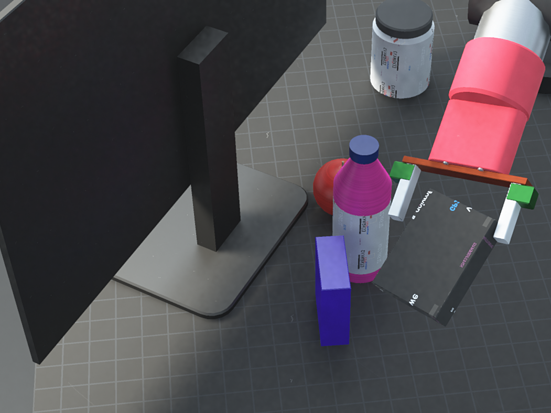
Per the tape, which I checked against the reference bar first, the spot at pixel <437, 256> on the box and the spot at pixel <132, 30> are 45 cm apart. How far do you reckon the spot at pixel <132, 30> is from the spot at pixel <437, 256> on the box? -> 45 cm.
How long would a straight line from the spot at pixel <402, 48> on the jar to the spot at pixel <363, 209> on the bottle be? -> About 41.8 cm.
